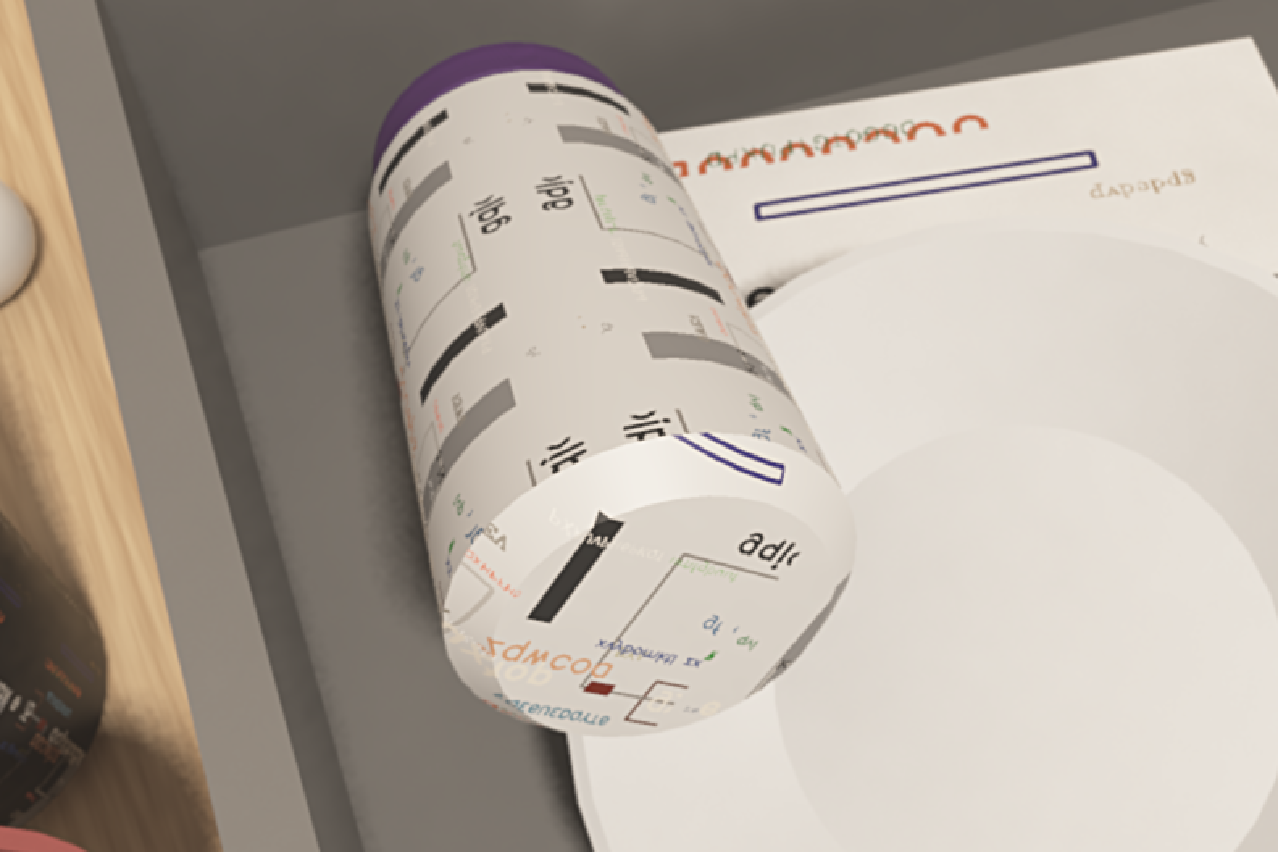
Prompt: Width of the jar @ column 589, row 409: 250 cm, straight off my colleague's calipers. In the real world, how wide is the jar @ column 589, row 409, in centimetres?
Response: Roughly 5.9 cm. The 250 cm figure must have the wrong number or unit.

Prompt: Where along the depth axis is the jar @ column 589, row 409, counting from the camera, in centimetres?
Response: 18.7 cm

